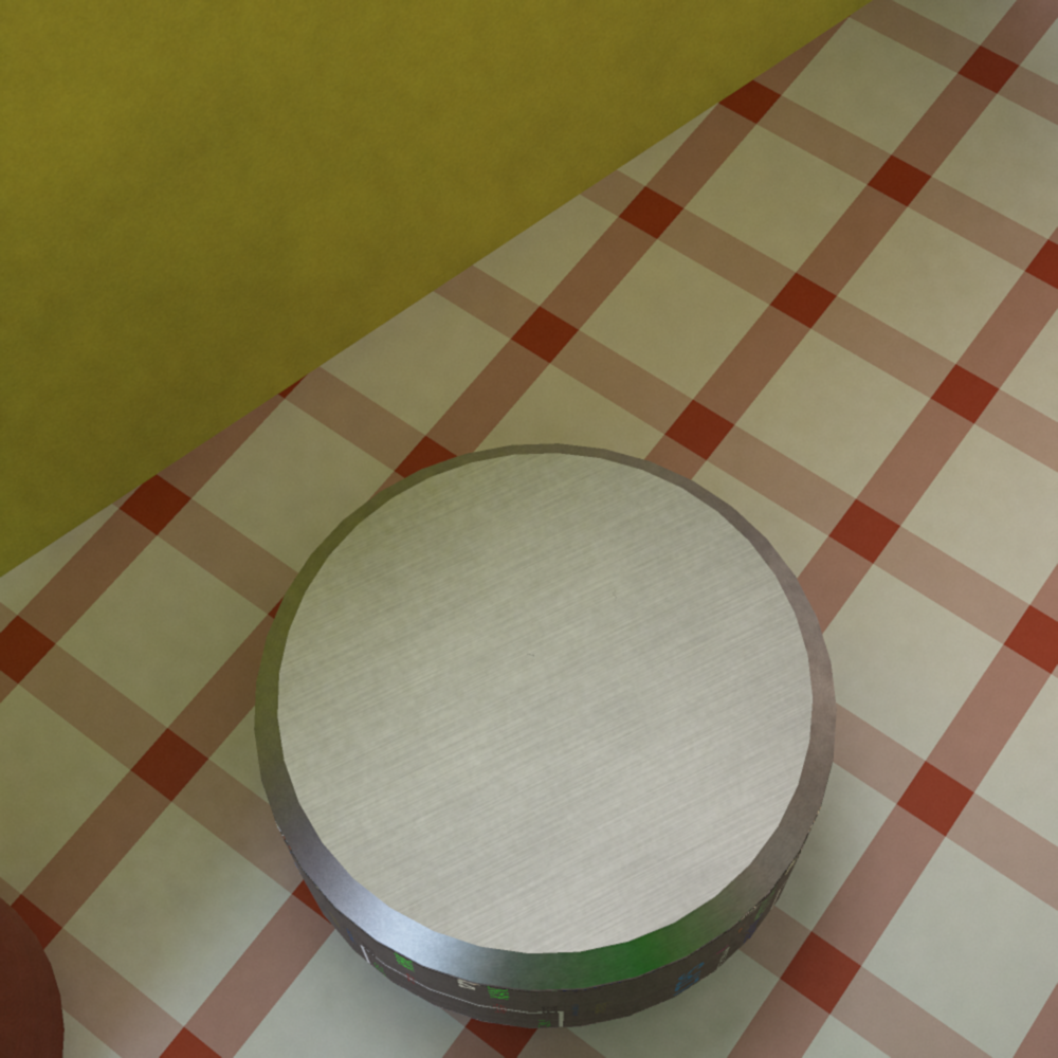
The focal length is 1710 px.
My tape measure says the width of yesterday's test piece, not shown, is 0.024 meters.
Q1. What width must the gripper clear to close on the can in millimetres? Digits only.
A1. 84

